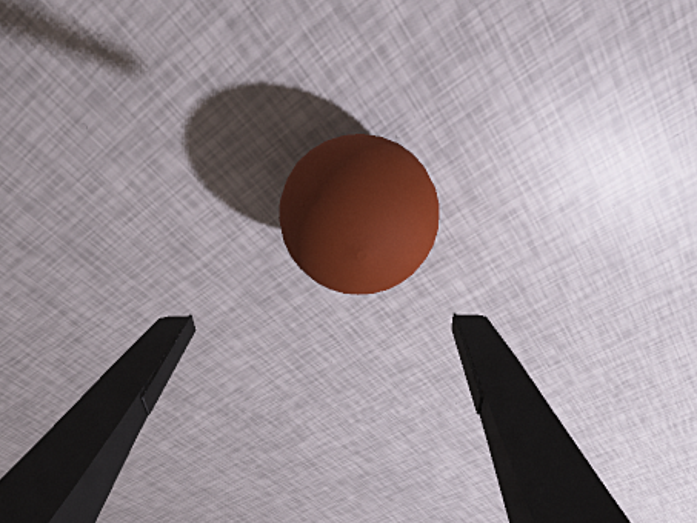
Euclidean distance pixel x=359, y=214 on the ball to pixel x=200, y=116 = 96 millimeters
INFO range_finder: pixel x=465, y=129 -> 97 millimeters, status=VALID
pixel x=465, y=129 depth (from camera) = 97 millimeters
